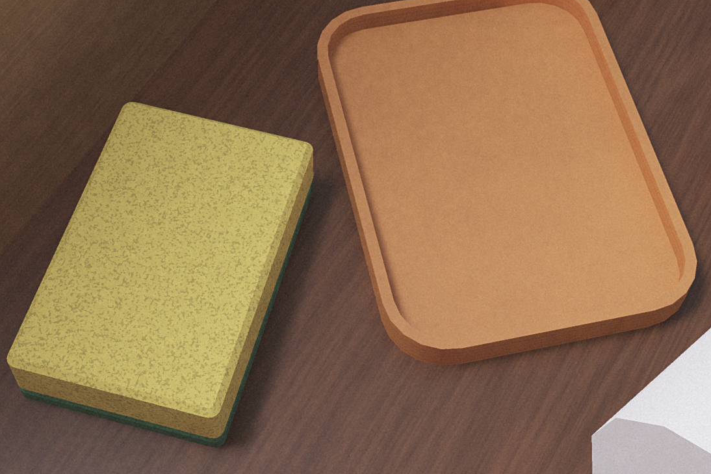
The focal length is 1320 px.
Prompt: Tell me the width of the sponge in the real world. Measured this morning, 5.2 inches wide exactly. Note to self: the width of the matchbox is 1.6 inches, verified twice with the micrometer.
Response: From what you told me, 5.2 inches.

